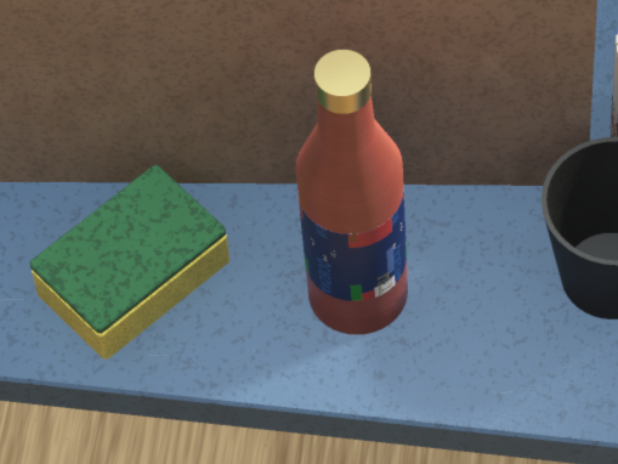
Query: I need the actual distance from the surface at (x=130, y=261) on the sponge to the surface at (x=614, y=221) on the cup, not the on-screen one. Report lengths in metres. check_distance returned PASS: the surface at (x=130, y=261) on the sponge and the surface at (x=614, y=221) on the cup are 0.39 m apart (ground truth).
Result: 0.39 m.
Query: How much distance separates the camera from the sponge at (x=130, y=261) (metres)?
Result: 2.39 m.
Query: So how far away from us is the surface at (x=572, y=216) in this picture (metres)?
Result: 2.4 m.
